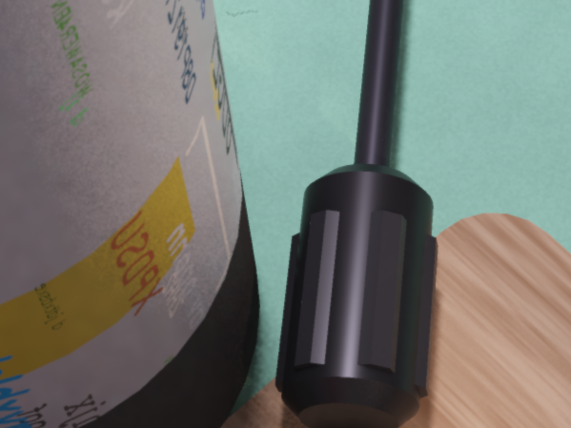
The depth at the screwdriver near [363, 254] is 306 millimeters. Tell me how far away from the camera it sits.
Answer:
306 millimeters.
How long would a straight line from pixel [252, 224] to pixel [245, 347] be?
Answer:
34 millimeters.
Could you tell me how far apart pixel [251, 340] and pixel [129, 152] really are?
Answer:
108 millimeters.
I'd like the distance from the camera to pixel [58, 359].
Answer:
248 millimeters.
